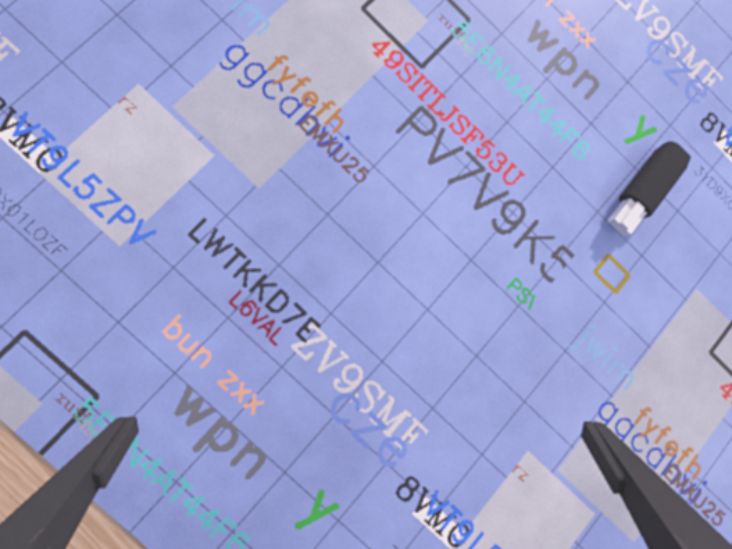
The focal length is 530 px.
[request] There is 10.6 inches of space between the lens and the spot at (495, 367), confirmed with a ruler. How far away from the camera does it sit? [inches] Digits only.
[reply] 10.6
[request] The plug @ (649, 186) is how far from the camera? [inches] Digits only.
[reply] 10.9
